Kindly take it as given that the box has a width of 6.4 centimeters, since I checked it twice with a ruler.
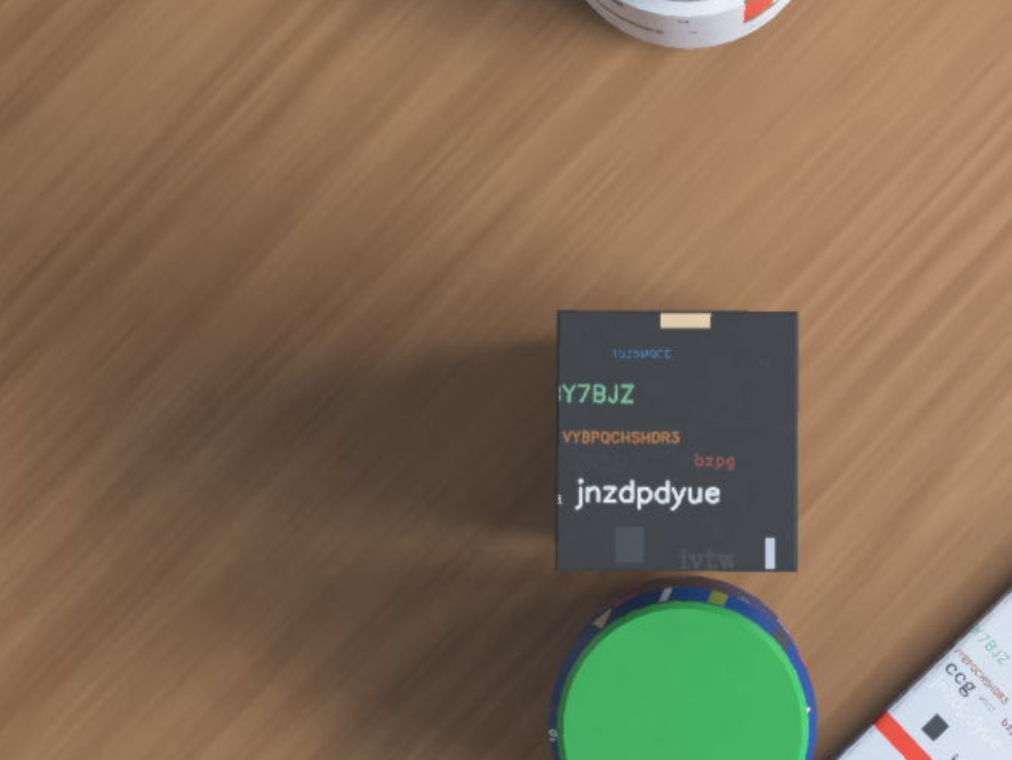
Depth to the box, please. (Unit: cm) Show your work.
Actual size ≈ 6.4 cm (given)
Opposite edges: (556, 440), (797, 440)
Apparent size = 797 - 556 = 241 px
Focal length ≈ 3160 px
Depth = focal length · actual size / apparent size = 3160 · 6.4 / 241 = 83.9 cm
